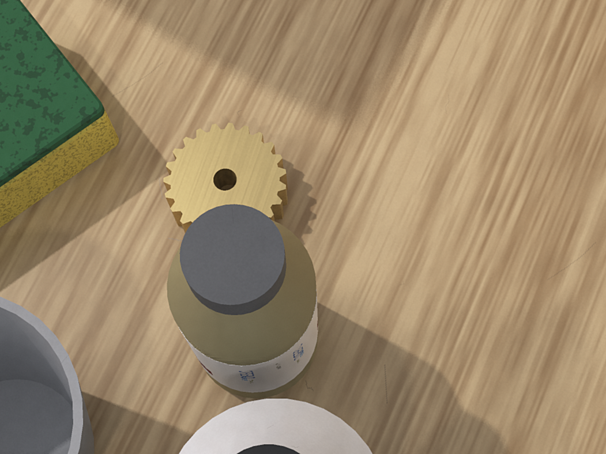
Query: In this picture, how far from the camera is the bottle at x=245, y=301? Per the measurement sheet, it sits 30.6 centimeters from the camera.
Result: 30.6 centimeters
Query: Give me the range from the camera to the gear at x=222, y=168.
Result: Around 42.4 centimeters
